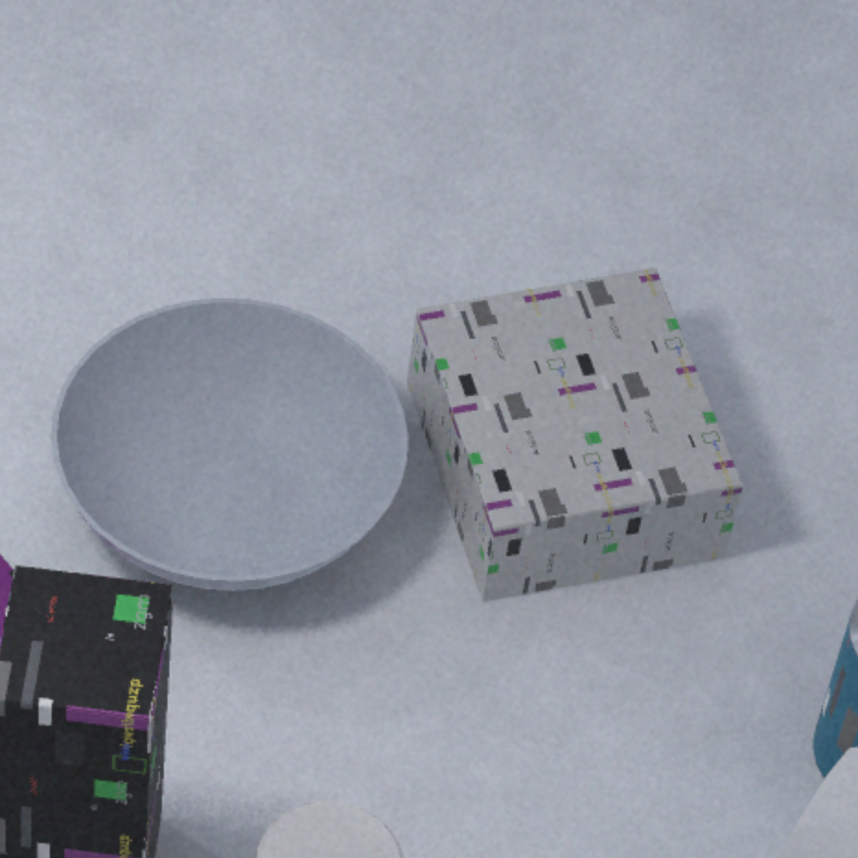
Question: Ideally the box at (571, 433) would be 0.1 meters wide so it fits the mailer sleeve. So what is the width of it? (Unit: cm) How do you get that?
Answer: Depth ≈ 194.4 cm
Edge pixels: (433, 457), (711, 408)
Apparent span = sqrt((711 - 433)^2 + (457 - 408)^2) = 282 px
Focal length ≈ 3860 px
Physical span = depth * apparent span / focal length = 194.4 * 282 / 3860 = 14.2 cm
